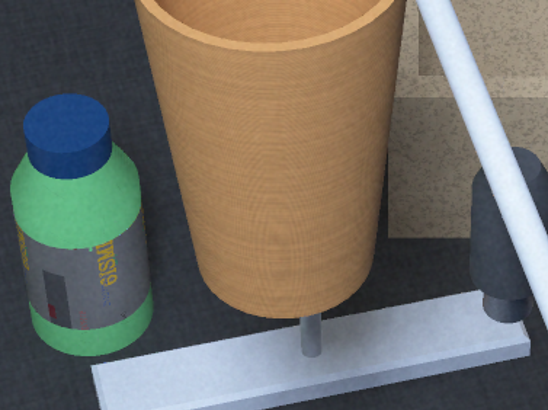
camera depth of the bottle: 89.2 centimeters
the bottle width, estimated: 4.5 centimeters
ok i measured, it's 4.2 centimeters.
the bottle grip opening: 4.2 centimeters
